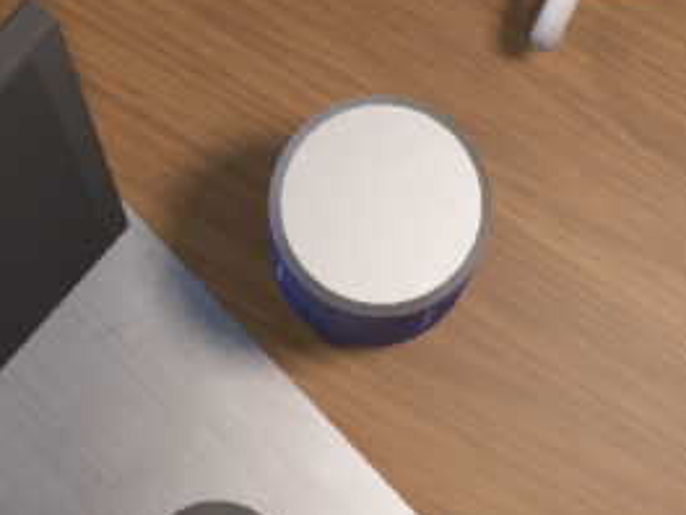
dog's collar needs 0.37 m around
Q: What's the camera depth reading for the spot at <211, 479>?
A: 1.09 m
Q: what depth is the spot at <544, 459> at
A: 1.09 m
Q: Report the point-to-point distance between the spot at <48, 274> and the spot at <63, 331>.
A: 0.21 m
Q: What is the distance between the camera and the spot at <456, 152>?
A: 0.99 m
